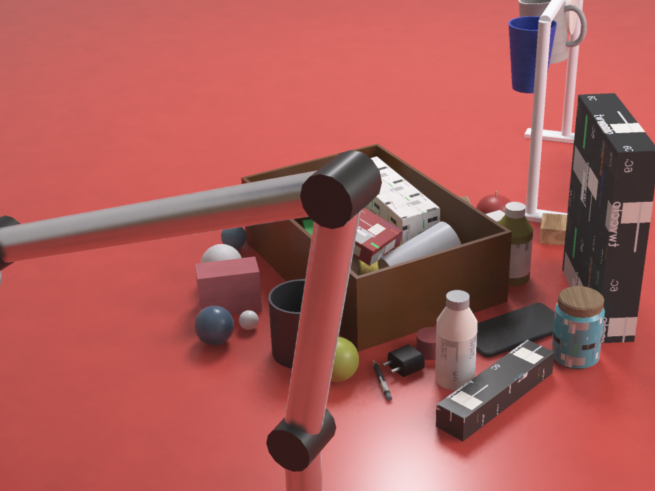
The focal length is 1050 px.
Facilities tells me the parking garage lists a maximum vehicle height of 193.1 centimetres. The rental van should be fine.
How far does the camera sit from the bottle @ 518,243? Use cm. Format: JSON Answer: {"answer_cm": 159.7}
